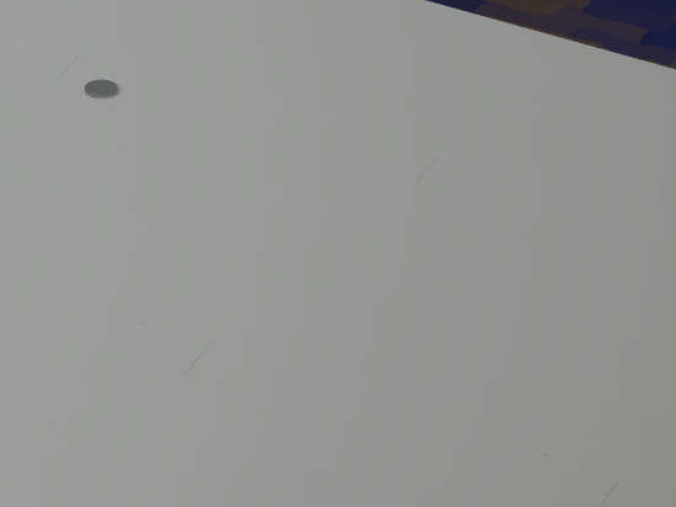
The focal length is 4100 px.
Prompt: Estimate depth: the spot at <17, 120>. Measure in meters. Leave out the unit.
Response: 2.21

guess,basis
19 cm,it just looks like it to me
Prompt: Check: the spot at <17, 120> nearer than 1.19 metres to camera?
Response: no

